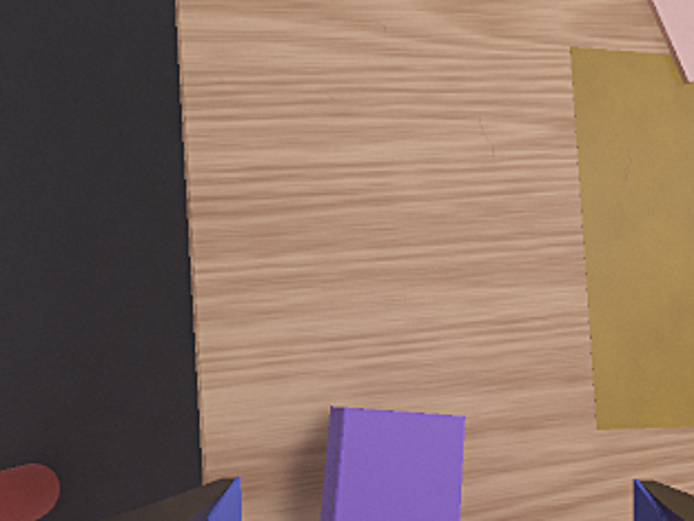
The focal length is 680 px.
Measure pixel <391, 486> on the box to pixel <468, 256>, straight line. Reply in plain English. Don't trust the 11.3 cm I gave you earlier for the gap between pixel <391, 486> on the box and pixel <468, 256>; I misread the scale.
Pixel <391, 486> on the box and pixel <468, 256> are 13.4 cm apart.
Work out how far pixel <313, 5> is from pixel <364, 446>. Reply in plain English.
Between pixel <313, 5> and pixel <364, 446>, the distance is 23.3 cm.
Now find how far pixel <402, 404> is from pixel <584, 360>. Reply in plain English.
Pixel <584, 360> and pixel <402, 404> are 9.8 cm apart.
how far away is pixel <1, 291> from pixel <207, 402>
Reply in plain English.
The direct distance between pixel <207, 402> and pixel <1, 291> works out to 104.8 cm.
